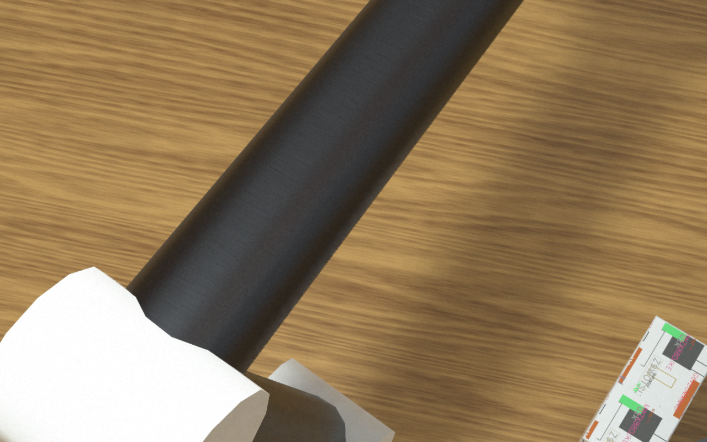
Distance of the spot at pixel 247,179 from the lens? 0.467 meters
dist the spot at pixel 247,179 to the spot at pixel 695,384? 0.389 meters
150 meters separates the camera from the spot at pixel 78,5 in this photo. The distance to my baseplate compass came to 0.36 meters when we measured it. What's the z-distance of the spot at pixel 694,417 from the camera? 0.943 meters
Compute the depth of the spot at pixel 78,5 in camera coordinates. About 1.077 meters, going by the photo. Is 150 meters a typo?
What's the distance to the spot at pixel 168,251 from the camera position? 0.452 meters
